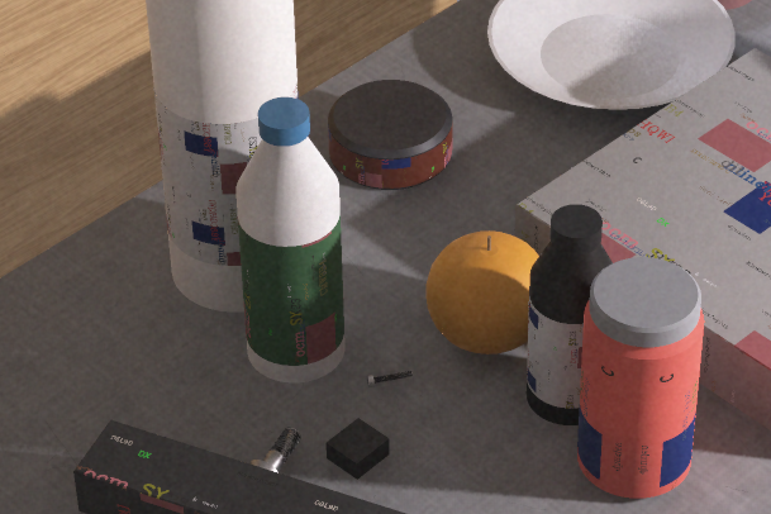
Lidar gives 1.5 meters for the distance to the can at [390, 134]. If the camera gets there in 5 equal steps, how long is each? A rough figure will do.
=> 0.3 meters
